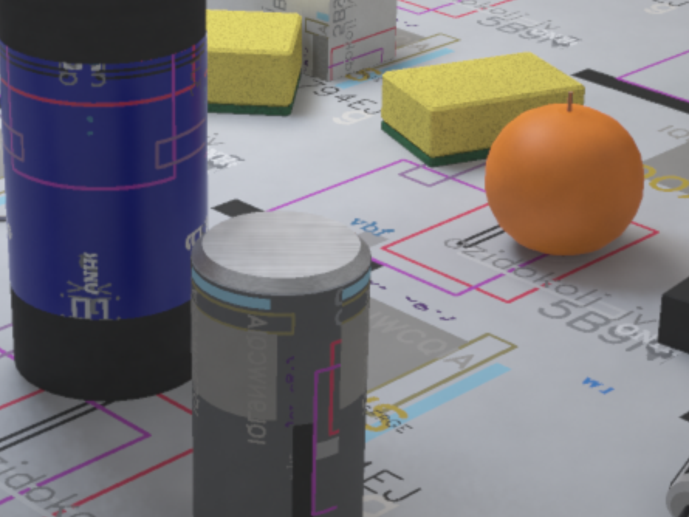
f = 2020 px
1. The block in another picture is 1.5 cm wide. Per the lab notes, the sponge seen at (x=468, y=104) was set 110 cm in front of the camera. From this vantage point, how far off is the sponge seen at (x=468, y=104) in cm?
110 cm
